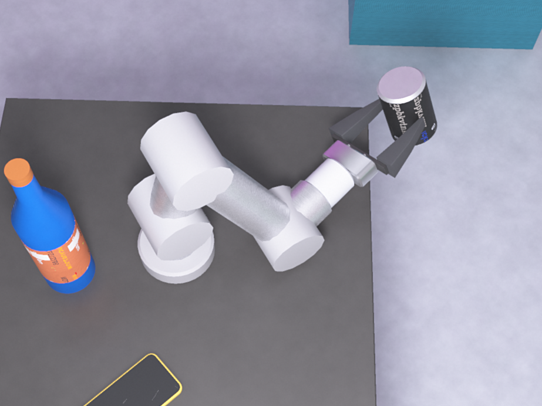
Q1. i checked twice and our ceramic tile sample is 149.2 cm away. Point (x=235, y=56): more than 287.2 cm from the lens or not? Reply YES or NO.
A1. NO

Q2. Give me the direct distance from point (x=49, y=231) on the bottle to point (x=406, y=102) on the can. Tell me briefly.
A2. Just about 54.1 cm.

